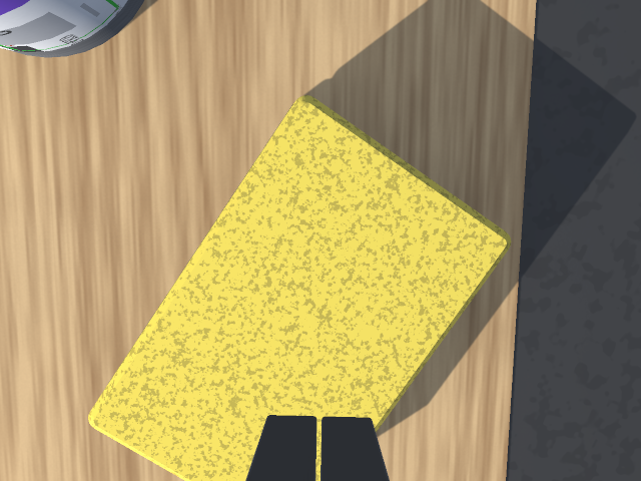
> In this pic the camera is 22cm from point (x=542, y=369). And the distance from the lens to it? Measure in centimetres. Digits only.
22
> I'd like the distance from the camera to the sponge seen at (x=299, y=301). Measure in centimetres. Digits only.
18
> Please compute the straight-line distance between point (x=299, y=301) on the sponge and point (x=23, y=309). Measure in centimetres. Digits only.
9.1
